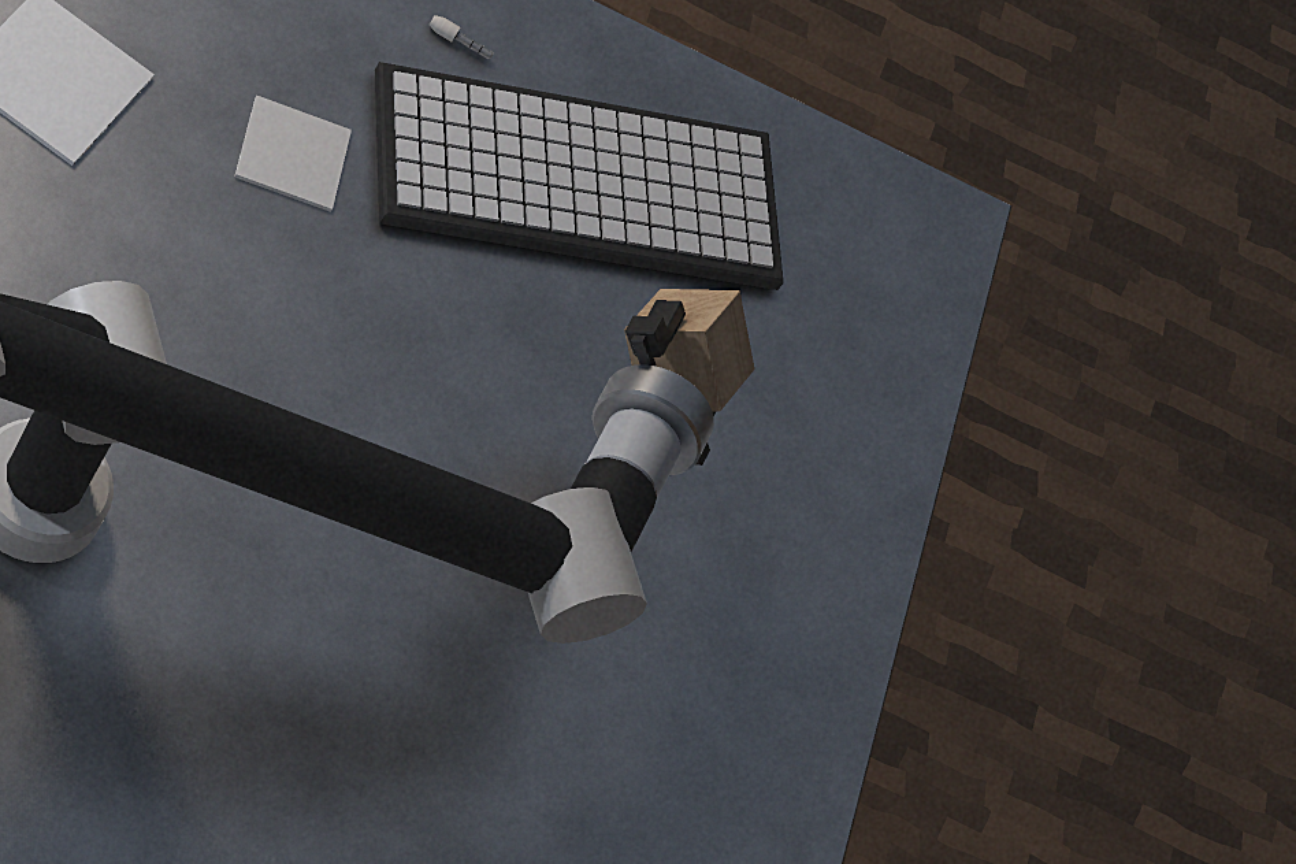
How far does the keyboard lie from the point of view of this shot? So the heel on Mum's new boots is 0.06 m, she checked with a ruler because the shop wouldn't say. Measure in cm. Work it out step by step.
True span ≈ 30.0 cm
Edges: (377, 142), (775, 209)
Span in pixels = √((775 − 377)² + (209 − 142)²) = 404 px
Focal length ≈ 3480 px
Distance from the camera = focal length × true span / span in pixels = 3480 × 30.0 / 404 = 258.4 cm
